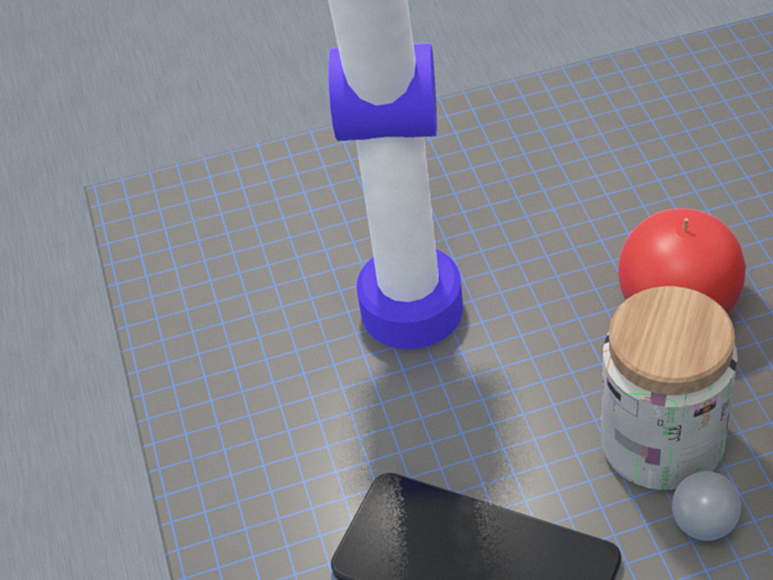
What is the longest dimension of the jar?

approx. 124mm

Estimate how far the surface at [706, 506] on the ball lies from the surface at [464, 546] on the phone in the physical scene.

approx. 142mm

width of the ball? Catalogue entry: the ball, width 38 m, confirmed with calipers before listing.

It looks closer to 38mm, so I'd double-check that 38 m.

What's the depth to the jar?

approx. 781mm

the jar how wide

approx. 73mm

